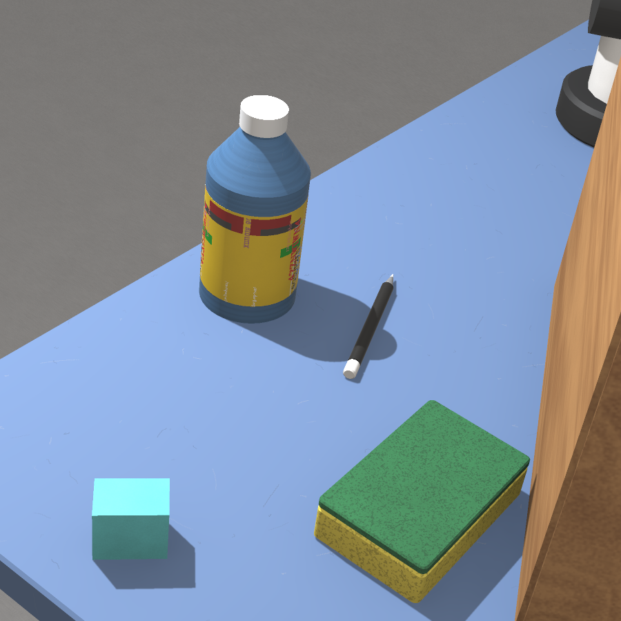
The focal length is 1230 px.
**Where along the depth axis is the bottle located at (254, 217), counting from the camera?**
779 millimeters

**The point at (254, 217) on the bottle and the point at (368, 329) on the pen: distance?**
115 millimeters

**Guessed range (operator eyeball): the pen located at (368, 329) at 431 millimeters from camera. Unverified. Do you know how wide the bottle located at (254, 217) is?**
65 millimeters

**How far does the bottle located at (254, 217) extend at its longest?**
156 millimeters

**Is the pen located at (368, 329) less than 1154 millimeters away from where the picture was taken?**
Yes

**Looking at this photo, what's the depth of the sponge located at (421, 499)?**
690 millimeters

